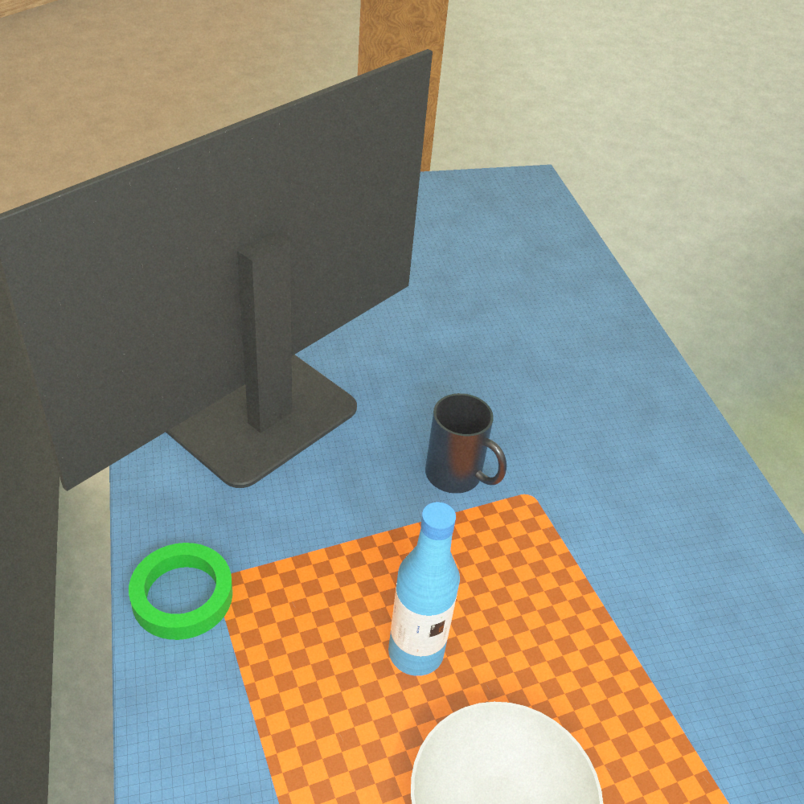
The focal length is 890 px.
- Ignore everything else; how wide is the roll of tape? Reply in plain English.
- Approximately 4.1 inches.
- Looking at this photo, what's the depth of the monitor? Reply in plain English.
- 38.7 inches.
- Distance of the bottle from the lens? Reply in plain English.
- Roughly 33 inches from the viewpoint.
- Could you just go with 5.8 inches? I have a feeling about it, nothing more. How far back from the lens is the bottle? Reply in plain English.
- About 33 inches.
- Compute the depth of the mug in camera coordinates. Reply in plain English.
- 42 inches, roughly.
